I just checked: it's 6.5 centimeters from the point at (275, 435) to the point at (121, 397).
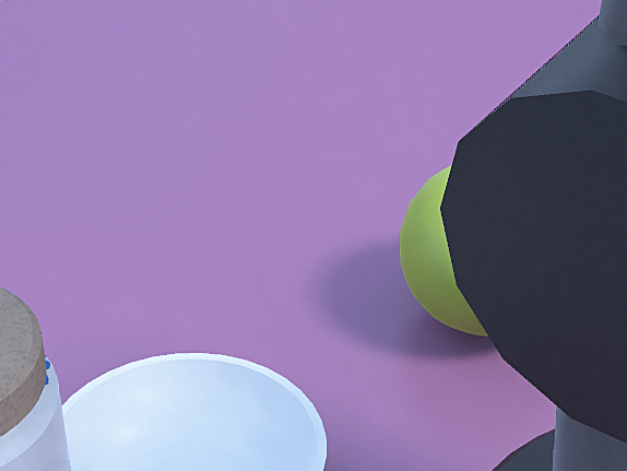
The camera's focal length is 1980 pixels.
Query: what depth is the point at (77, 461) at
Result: 78.5 centimeters
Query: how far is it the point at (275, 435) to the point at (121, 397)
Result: 6.5 centimeters
